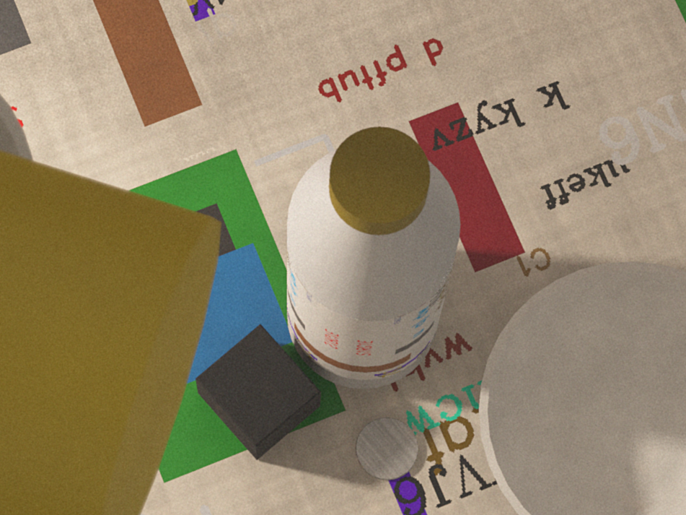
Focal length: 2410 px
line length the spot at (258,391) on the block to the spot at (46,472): 45 cm.
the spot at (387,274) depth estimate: 75 cm.
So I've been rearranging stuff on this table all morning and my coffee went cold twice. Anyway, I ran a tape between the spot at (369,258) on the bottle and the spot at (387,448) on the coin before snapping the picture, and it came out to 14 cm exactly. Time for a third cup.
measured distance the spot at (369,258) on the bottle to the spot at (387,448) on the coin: 14 cm.
